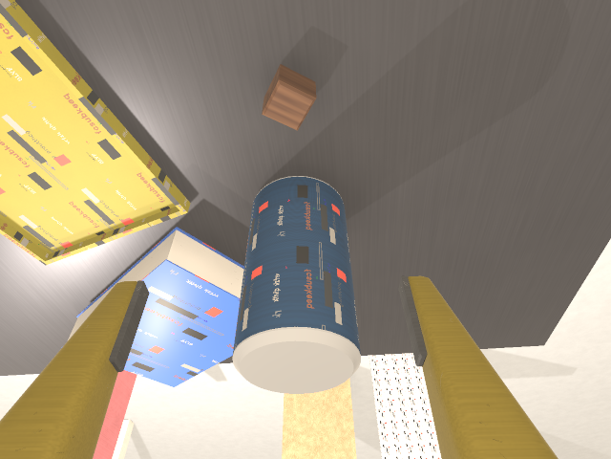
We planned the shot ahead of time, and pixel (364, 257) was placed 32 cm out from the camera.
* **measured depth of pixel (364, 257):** 32 cm
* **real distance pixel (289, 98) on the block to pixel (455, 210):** 15 cm
